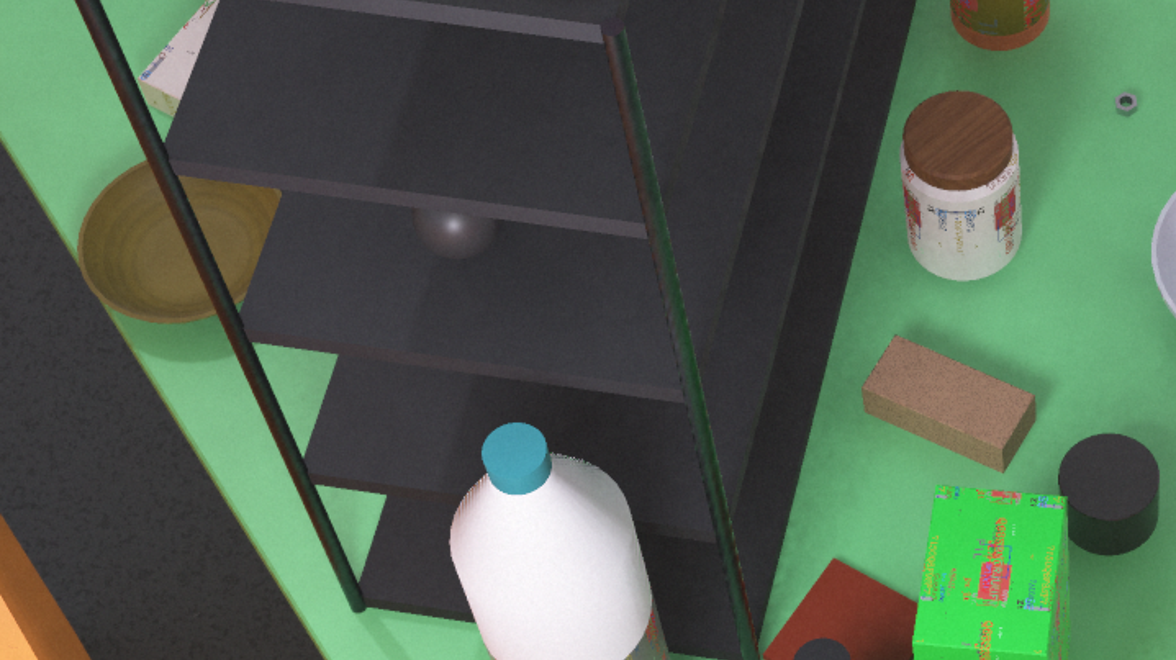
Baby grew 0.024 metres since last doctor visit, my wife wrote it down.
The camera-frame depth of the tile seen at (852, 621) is 1.74 metres.
